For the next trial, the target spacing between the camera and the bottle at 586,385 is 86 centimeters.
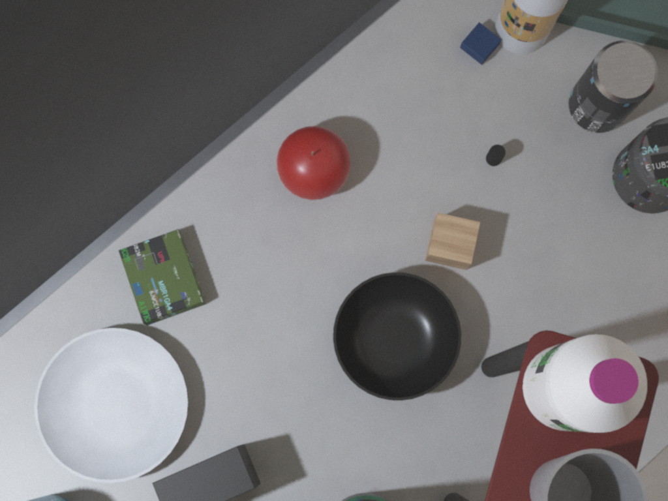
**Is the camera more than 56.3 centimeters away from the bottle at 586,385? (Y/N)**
Y

